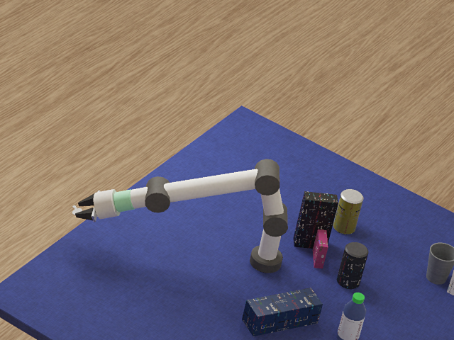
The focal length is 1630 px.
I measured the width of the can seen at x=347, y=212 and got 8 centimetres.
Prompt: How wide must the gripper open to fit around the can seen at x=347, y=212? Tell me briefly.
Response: 8 centimetres, as you mentioned.

